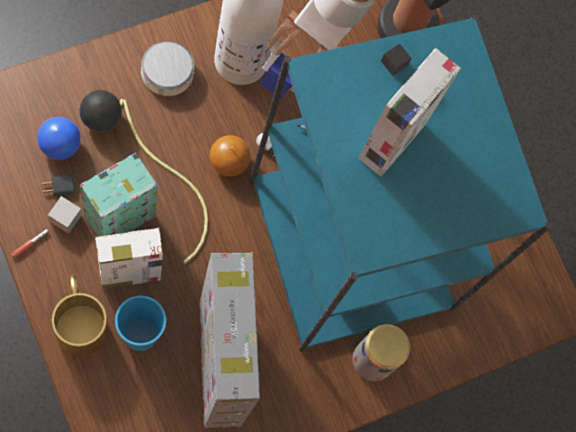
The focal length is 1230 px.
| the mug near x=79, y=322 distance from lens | 1.87 m |
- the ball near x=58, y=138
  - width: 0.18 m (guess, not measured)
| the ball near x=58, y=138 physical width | 0.07 m |
